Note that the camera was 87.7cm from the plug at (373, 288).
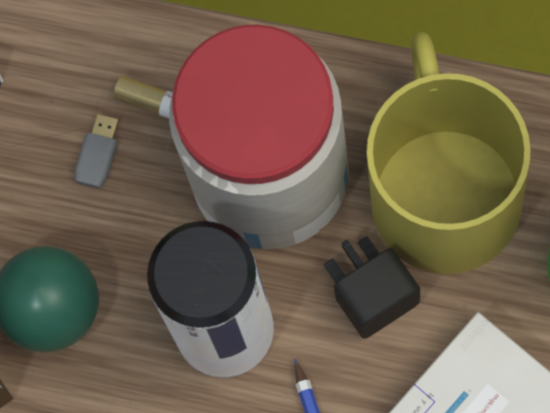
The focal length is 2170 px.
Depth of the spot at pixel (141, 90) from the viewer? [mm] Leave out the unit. 927
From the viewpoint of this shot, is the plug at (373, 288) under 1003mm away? yes
